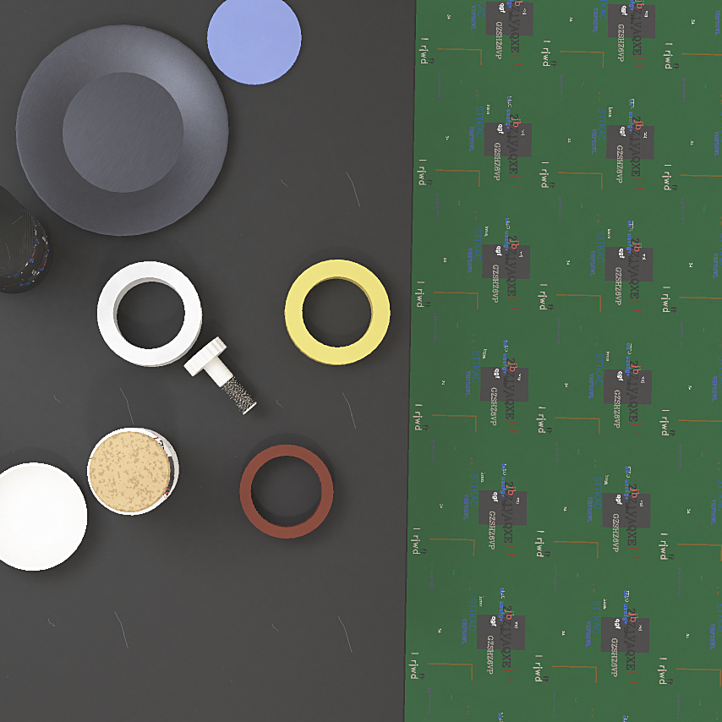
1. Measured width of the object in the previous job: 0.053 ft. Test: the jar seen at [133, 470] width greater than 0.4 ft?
No
